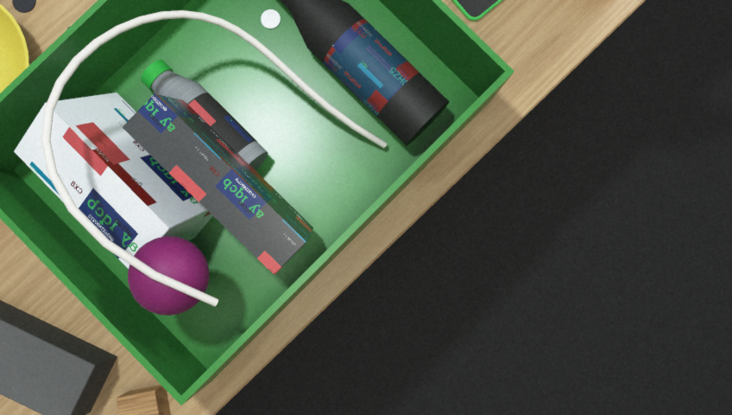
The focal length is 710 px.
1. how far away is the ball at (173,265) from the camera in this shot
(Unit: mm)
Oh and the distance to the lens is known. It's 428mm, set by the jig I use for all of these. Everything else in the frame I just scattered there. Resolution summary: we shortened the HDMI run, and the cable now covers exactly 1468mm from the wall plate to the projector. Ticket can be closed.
428mm
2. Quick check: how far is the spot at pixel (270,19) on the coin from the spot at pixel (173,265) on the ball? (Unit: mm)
About 219mm
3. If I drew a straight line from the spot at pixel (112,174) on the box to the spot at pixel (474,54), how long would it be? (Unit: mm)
About 249mm
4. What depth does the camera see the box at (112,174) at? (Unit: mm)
About 455mm
